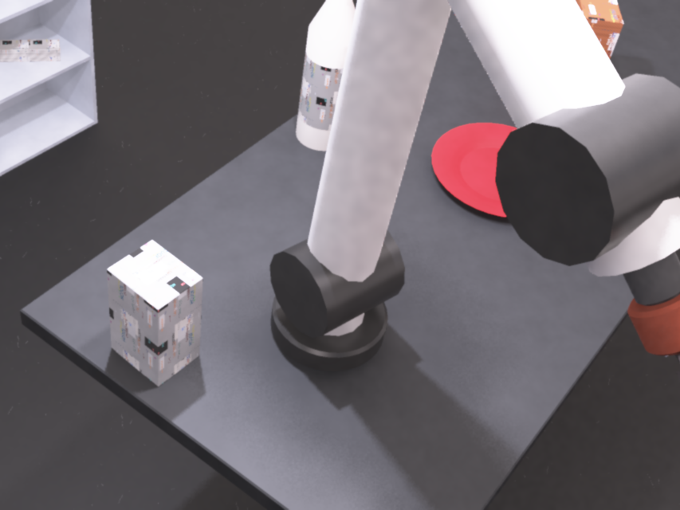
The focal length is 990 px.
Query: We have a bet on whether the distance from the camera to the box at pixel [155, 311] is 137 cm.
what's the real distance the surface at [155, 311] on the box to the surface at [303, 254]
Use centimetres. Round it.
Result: 18 cm
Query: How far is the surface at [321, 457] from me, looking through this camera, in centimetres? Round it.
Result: 111 cm
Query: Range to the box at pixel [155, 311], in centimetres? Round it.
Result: 106 cm
